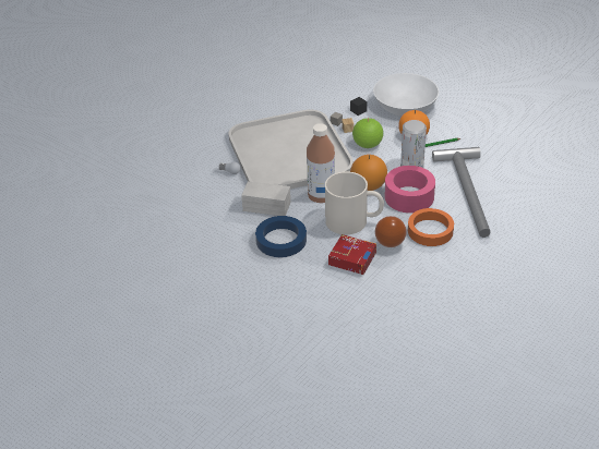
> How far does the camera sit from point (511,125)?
7.8 feet
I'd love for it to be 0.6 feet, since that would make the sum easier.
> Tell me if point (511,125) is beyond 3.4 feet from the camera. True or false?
true
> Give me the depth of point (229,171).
7.3 feet
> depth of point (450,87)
8.2 feet
